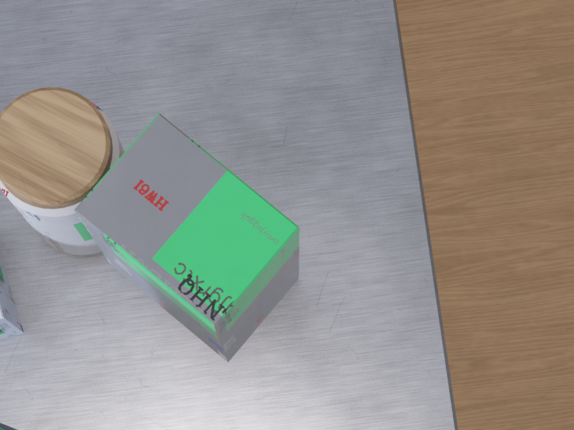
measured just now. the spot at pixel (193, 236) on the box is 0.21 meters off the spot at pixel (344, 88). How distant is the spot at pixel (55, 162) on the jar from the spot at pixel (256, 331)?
0.18 meters
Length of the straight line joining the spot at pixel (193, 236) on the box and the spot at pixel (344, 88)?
0.21 meters
